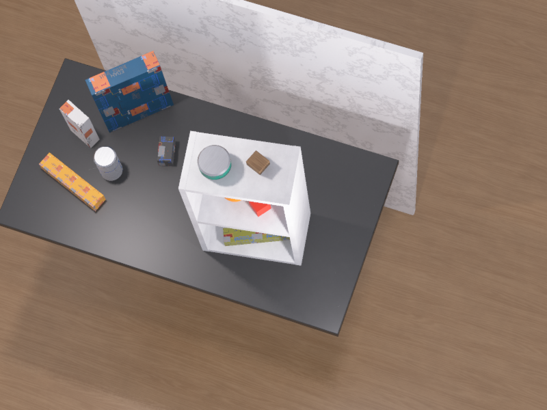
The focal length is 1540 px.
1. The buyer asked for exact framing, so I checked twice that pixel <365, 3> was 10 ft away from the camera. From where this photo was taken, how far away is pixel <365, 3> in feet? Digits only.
10
